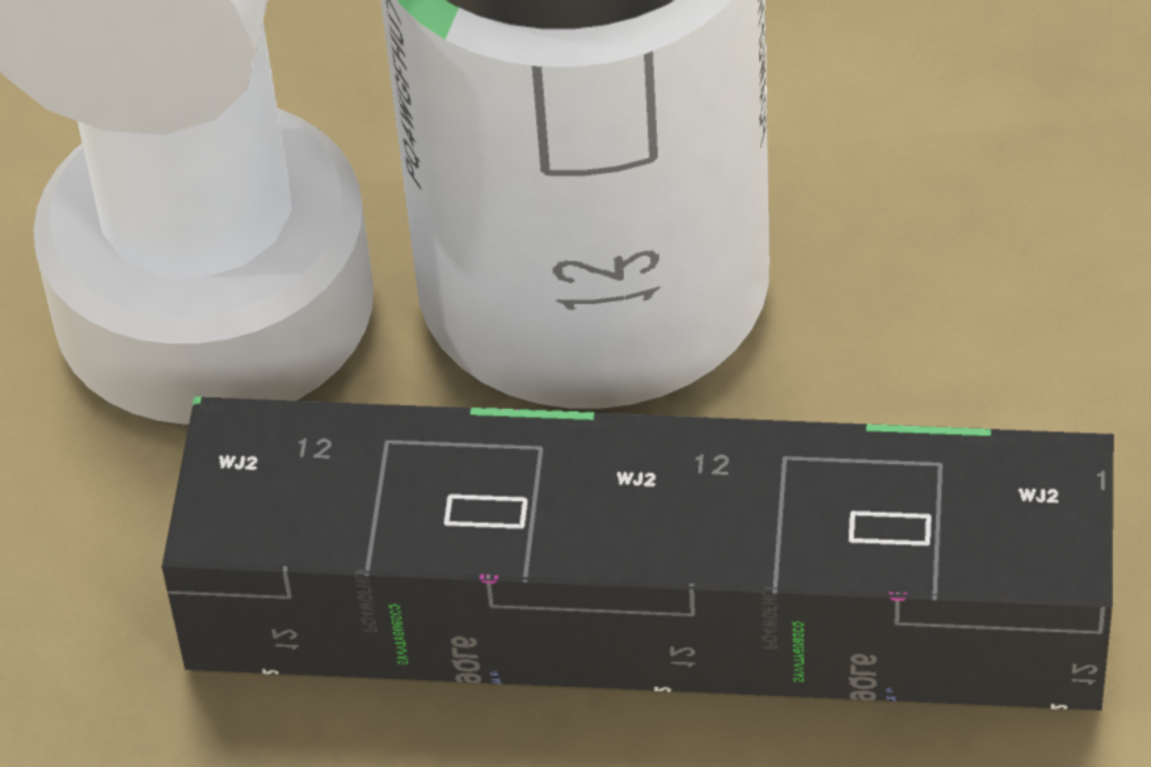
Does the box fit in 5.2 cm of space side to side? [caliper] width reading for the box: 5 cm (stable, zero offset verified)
Yes.
